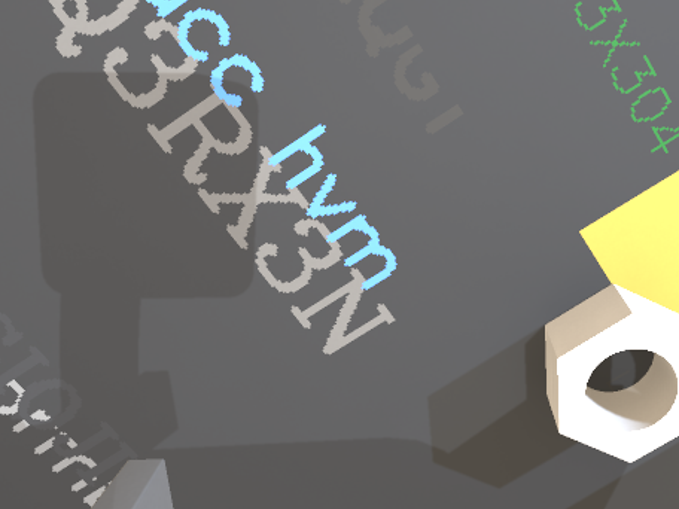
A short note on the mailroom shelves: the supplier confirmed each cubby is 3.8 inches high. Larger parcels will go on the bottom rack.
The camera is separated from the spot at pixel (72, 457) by 7.6 inches.
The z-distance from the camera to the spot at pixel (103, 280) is 6.9 inches.
